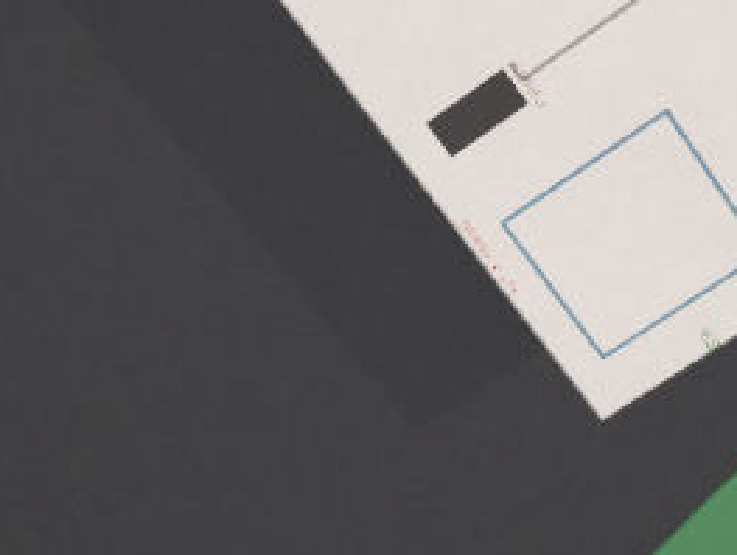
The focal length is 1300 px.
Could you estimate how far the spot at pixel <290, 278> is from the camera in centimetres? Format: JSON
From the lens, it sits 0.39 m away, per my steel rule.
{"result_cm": 39}

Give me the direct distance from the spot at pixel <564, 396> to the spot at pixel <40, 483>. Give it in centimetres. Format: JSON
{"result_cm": 16.8}

